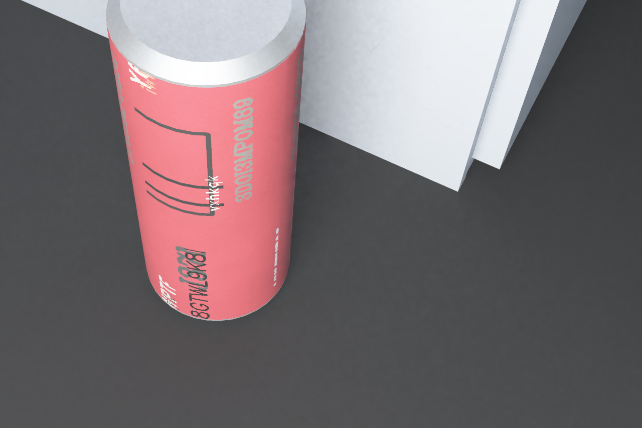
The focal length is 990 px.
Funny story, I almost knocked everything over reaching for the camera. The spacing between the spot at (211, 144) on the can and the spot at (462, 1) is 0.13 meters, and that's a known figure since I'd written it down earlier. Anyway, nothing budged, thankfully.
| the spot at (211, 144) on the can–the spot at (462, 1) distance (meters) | 0.13 |
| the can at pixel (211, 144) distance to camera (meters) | 0.332 |
